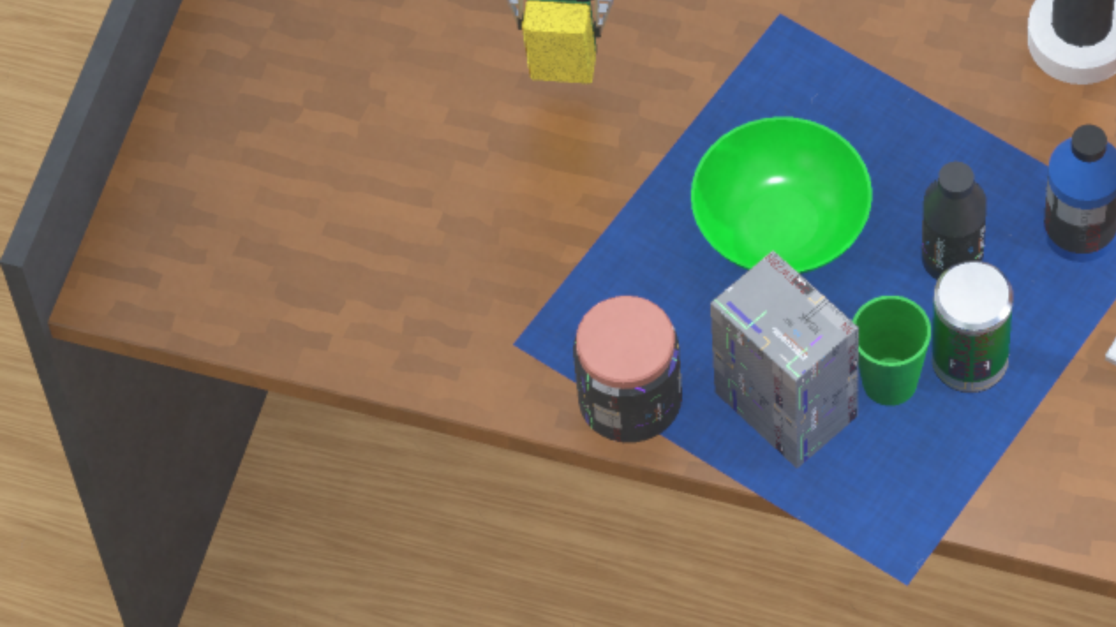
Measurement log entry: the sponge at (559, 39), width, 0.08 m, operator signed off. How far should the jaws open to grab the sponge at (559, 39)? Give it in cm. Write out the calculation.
Actual span = 8.0 cm (from the question)
Answer: 8.0 cm
